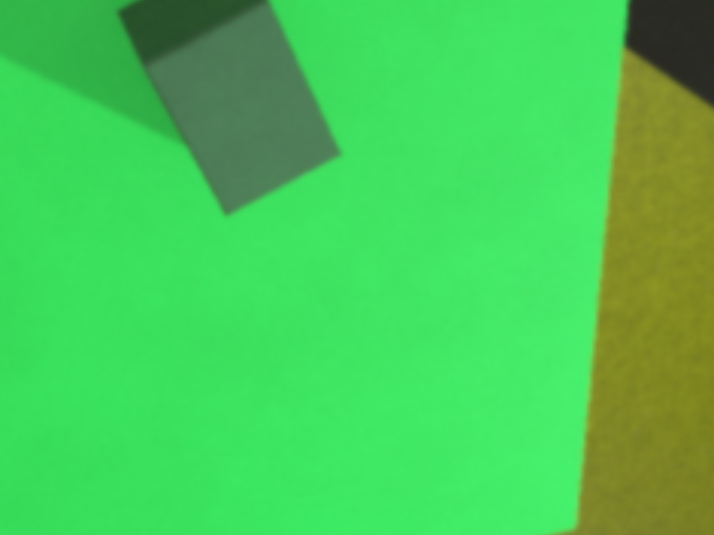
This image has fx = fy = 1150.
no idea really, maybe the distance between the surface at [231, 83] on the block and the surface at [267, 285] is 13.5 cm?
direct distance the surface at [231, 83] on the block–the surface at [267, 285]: 12.9 cm
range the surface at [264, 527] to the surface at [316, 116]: 23.8 cm
